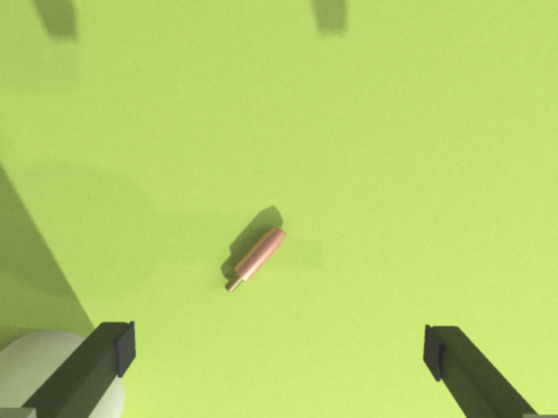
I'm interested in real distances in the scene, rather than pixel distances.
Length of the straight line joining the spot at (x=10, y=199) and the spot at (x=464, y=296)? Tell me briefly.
I get 23.8cm.
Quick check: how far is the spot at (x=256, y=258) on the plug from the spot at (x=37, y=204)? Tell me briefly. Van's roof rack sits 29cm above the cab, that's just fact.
~11.3cm
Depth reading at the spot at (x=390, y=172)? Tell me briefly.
22.7cm, roughly.
